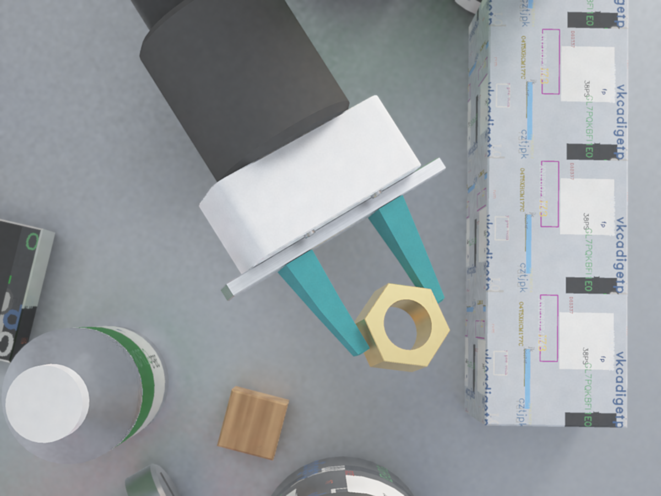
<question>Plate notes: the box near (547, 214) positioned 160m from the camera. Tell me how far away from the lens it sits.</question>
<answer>It looks closer to 0.521m, so I'd double-check that 160m.</answer>
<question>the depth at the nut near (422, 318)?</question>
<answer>0.47m</answer>
